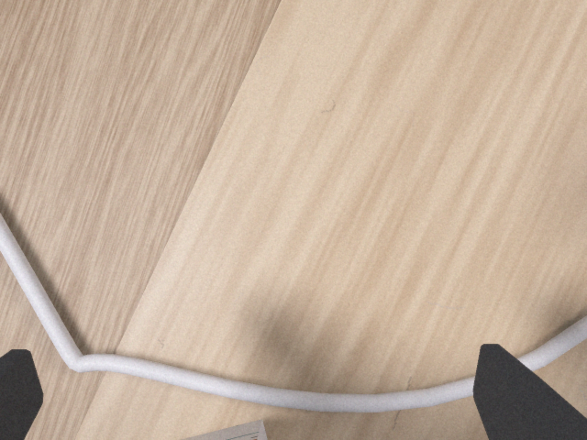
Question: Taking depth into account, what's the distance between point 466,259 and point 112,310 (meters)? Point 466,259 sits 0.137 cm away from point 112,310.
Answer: It looks closer to 0.137 m, so I'd double-check that 0.137 cm.

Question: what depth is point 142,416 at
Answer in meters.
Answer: 0.192 m

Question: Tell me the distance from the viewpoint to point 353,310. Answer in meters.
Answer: 0.191 m

